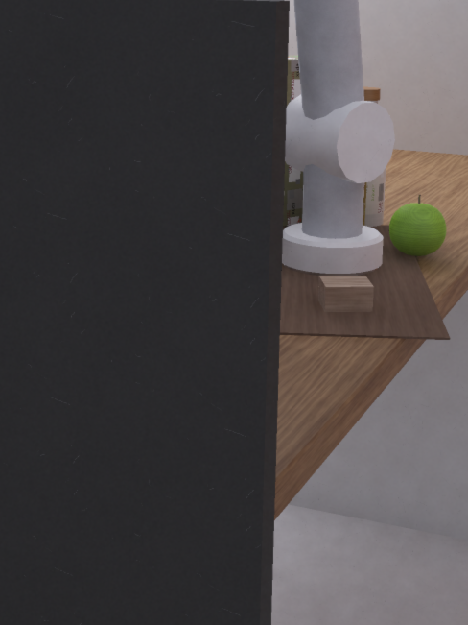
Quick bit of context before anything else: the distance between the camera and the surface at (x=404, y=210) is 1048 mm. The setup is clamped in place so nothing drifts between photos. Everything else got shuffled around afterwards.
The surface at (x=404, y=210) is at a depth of 1048 mm.
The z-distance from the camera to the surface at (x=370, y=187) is 1165 mm.
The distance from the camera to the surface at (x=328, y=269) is 987 mm.
